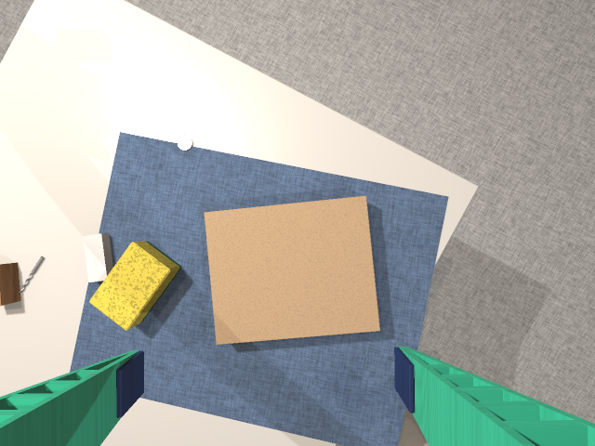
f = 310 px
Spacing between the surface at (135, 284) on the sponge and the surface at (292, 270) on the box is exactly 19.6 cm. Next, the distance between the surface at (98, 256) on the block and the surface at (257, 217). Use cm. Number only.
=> 22.2
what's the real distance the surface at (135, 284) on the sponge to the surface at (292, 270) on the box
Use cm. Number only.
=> 19.6
